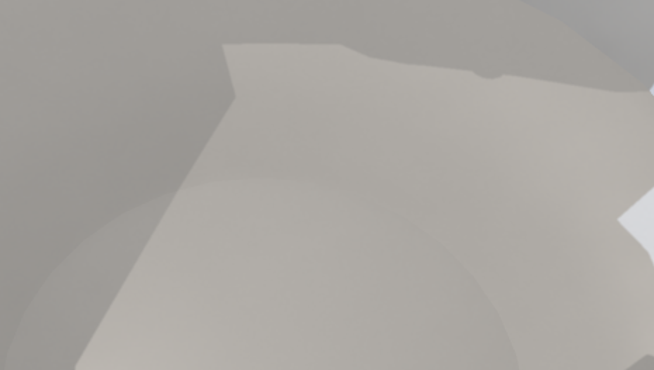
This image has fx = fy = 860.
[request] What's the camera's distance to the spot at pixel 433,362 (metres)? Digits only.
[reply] 0.14
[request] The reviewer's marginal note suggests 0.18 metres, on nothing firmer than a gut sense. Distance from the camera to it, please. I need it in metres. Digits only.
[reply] 0.14
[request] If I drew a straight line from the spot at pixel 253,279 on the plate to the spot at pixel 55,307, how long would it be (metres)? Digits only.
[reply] 0.03
